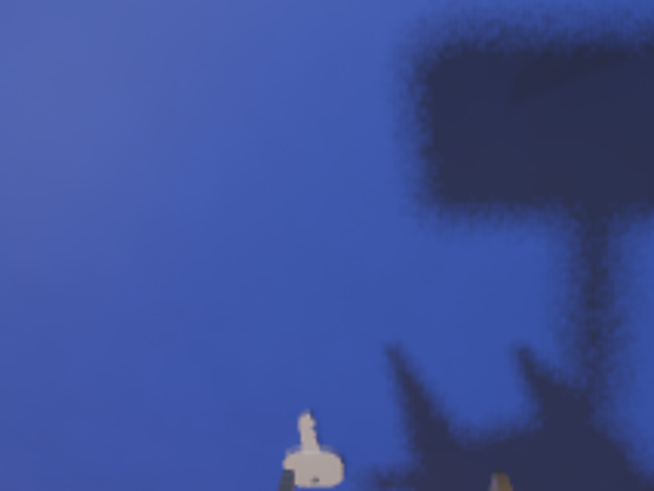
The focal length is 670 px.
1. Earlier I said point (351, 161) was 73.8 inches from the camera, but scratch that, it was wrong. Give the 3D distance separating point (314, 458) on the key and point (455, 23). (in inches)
7.1 inches
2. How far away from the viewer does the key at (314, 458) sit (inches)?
10.7 inches
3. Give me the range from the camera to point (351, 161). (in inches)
7.7 inches
